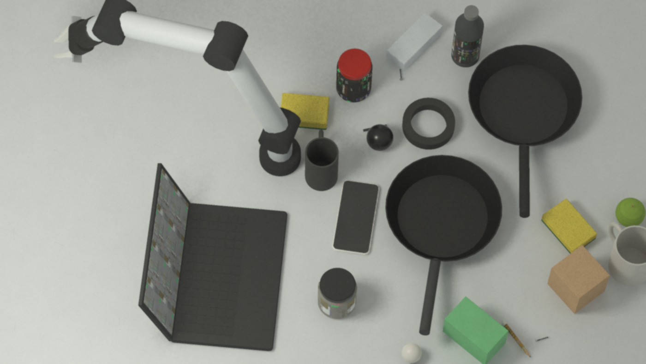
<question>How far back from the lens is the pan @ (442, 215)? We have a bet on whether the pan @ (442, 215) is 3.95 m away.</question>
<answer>about 4.58 m</answer>
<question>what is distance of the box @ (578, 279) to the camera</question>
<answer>about 4.43 m</answer>
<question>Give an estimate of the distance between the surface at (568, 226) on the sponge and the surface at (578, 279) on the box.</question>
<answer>about 0.15 m</answer>
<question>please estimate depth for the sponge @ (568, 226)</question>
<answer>about 4.55 m</answer>
